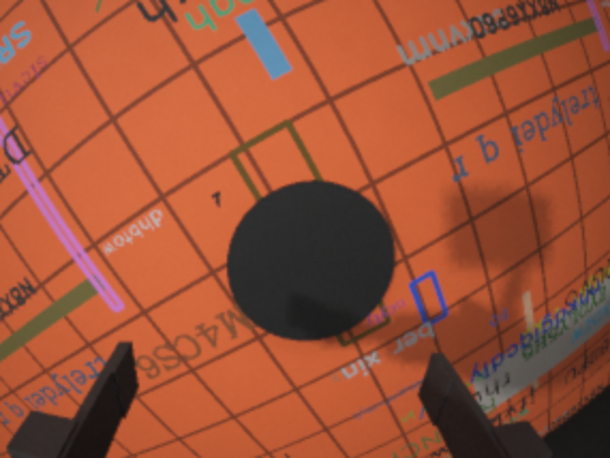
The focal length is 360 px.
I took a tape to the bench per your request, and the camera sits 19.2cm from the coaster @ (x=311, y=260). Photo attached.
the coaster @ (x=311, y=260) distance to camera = 19.2cm
